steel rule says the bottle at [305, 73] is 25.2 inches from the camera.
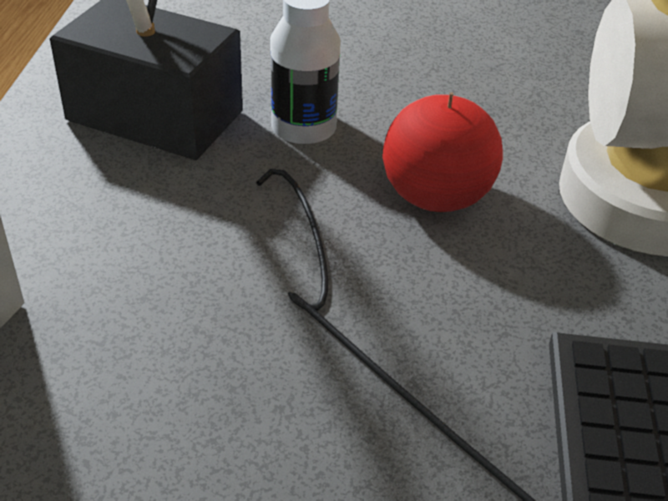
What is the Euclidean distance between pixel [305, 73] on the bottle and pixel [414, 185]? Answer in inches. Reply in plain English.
Straight line: 4.7 inches.
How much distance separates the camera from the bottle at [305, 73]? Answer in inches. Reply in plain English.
Depth: 25.2 inches.
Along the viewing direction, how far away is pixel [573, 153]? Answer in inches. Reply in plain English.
The depth is 24.6 inches.
